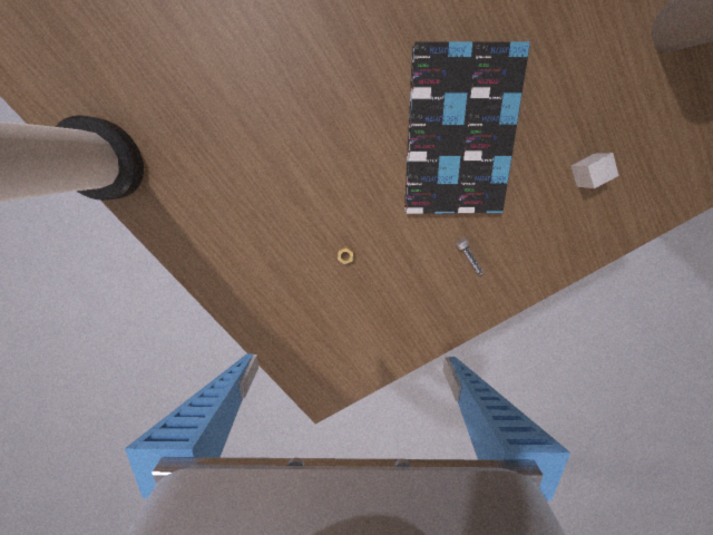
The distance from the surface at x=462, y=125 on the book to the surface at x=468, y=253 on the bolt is 153 millimetres.
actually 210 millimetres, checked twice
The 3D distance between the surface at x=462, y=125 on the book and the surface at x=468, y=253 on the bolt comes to 210 millimetres.
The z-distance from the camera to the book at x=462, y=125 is 451 millimetres.
